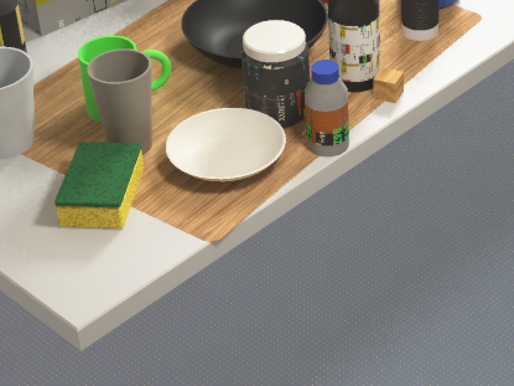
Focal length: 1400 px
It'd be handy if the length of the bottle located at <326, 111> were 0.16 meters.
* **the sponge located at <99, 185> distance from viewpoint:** 1.46 meters
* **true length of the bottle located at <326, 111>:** 0.11 meters
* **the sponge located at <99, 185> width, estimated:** 0.08 meters
